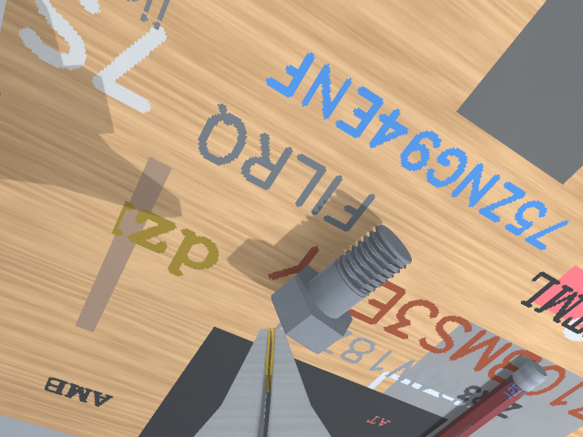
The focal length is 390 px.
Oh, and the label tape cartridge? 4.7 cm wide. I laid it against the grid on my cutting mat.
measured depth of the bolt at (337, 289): 15.5 cm.
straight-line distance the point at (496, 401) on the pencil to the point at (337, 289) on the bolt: 13.6 cm.
